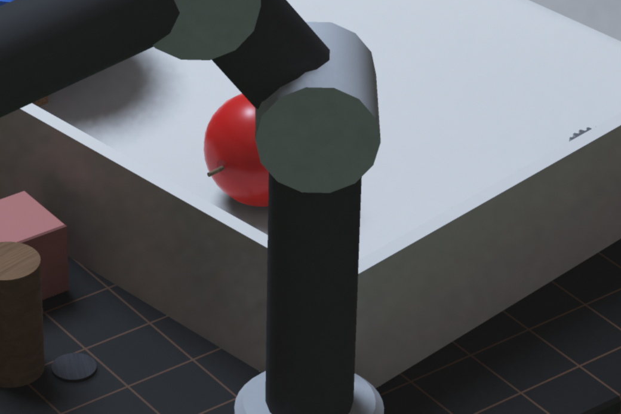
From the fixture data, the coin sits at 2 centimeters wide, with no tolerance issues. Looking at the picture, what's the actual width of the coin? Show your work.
Real span = 2.0 cm (from the question)
So the width is 2.0 cm.
